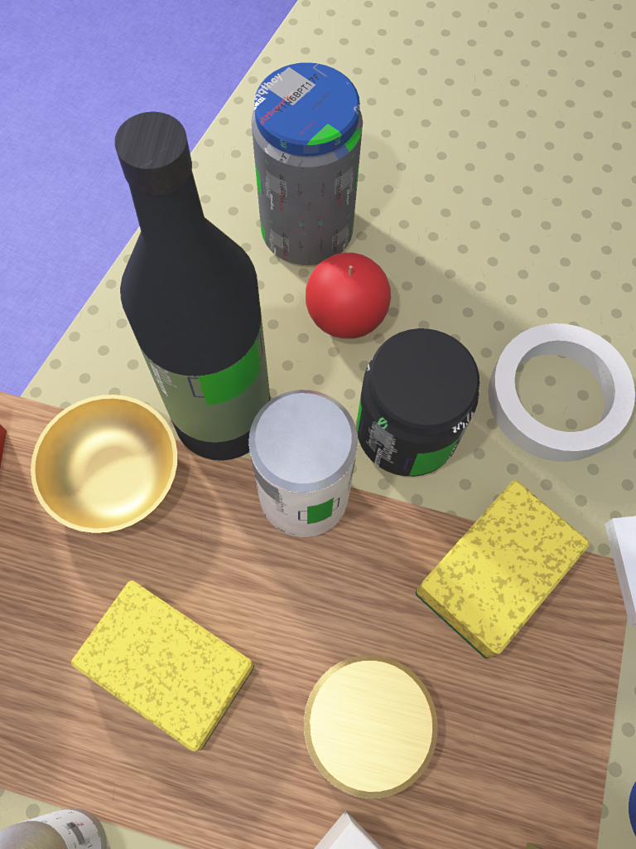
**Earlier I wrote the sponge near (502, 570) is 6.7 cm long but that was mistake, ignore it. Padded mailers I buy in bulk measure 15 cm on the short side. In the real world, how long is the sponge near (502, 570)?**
about 10.7 cm

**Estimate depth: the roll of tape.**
about 61.5 cm

